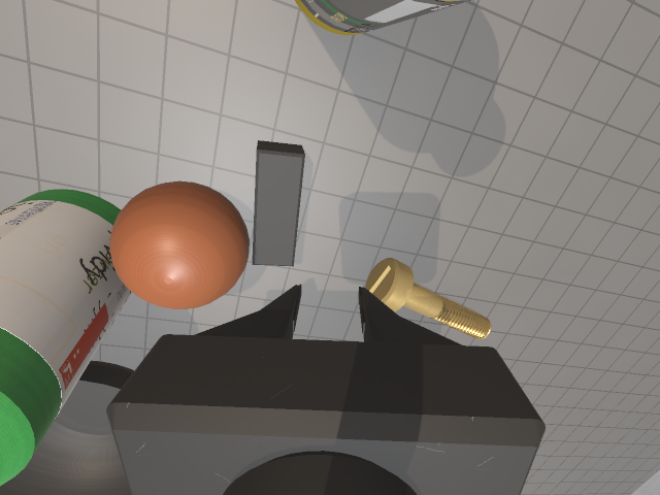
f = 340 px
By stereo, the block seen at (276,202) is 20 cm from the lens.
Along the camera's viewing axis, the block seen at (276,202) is 20 cm out.
